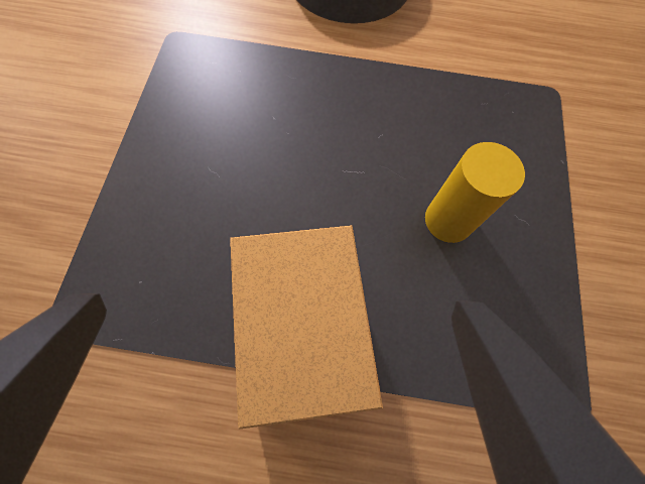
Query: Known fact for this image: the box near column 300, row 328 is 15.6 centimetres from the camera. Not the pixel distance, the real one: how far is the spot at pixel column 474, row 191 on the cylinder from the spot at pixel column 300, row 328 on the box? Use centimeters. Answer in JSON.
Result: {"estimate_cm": 10.3}
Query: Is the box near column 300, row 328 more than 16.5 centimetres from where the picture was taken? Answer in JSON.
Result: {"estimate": false}
